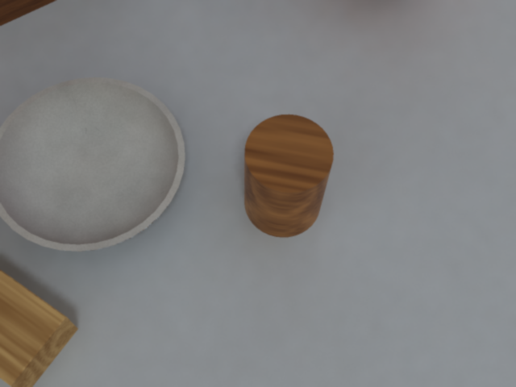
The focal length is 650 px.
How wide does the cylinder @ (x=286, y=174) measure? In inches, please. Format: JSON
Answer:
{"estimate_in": 1.4}
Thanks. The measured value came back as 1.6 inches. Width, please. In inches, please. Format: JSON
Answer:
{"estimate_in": 1.6}
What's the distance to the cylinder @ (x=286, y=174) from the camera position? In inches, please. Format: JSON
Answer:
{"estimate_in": 12}
